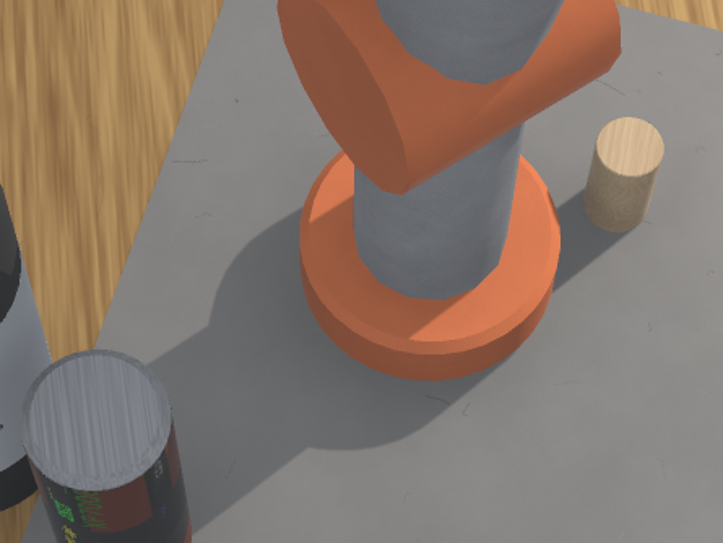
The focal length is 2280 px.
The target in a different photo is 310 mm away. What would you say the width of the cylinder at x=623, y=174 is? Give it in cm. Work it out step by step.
Distance from the camera ~ 92.6 cm
Opposite edges: (589, 166), (654, 182)
Apparent span = sqrt((654 - 589)**2 + (182 - 166)**2) = 67 px
Actual span = distance from the camera * apparent span / focal length = 92.6 * 67 / 2280 = 2.7 cm
